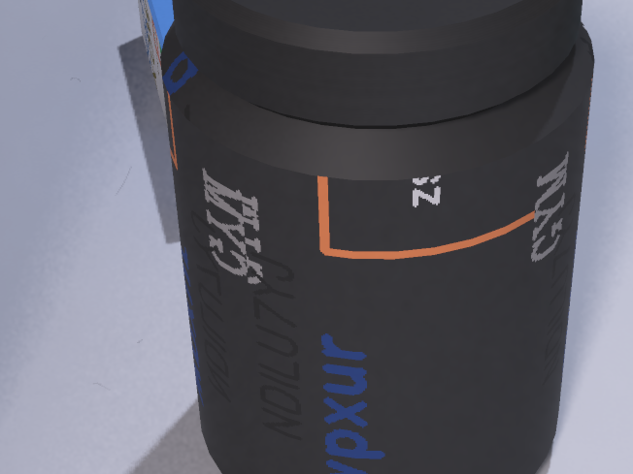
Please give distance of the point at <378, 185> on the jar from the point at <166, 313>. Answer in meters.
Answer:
approximately 0.107 m
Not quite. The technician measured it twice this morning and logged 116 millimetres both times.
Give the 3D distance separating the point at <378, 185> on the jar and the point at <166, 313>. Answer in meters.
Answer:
0.116 m
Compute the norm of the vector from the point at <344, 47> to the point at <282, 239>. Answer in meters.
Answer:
approximately 0.035 m
